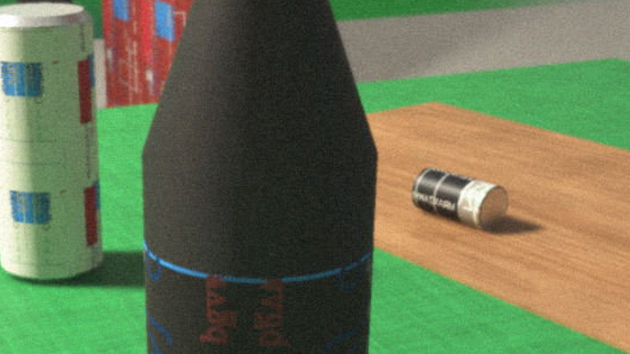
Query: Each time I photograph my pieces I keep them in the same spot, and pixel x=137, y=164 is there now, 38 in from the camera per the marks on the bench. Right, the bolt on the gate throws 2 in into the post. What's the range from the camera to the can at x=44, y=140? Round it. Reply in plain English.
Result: The depth of the can at x=44, y=140 is 26 in.
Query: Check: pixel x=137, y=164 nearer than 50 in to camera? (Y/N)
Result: Y
